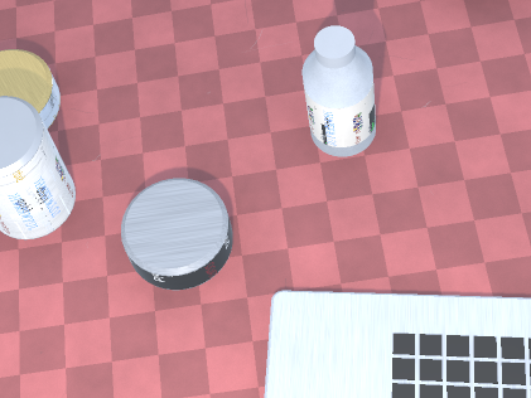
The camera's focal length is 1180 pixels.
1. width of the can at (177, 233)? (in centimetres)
8.2 centimeters
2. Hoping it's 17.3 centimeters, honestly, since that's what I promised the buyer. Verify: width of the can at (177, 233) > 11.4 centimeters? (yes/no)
no
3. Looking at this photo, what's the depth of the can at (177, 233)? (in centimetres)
90.9 centimeters
